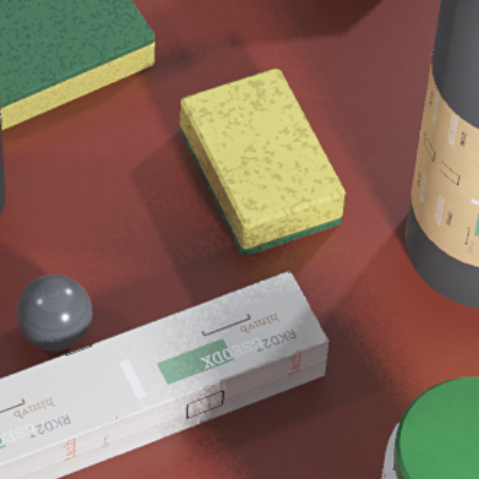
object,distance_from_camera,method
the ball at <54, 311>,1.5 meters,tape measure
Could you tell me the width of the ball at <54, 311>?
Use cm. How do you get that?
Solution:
Distance from the camera = 150.0 cm (given)
Endpoints: (21, 328), (87, 295)
Apparent size = sqrt((87 - 21)^2 + (328 - 295)^2) = 74 px
Focal length ≈ 2810 px
Physical size = distance from the camera * apparent size / focal length = 150.0 * 74 / 2810 = 4.0 cm
